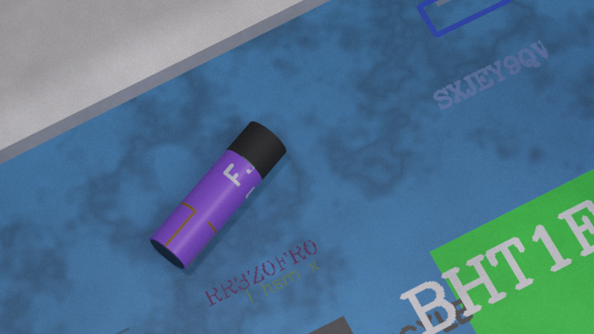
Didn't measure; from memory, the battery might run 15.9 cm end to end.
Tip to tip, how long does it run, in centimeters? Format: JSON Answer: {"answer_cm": 7.2}
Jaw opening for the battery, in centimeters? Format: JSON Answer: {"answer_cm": 2.1}
